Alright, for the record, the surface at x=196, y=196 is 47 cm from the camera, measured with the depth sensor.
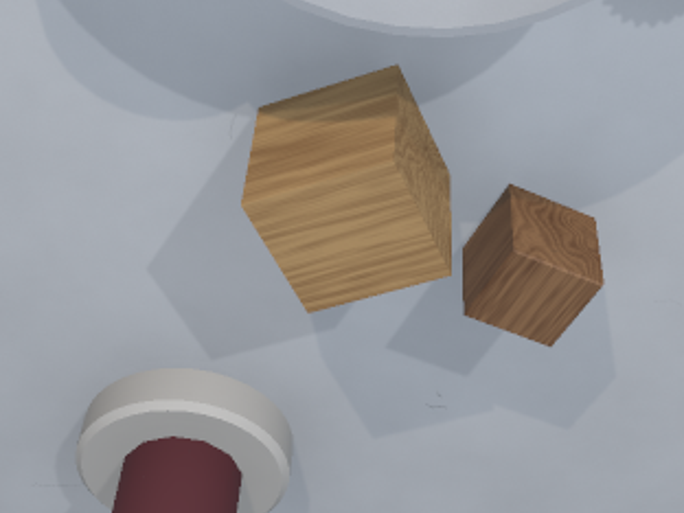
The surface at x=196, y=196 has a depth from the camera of 47 cm.
